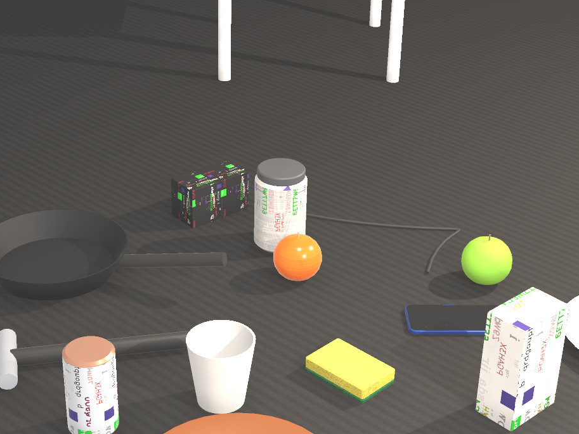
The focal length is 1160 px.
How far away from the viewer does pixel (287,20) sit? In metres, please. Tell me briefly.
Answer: In camera coordinates, pixel (287,20) has a depth of 2.97m.
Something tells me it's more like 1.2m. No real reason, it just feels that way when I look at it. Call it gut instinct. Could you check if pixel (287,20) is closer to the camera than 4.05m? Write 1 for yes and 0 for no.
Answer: 1
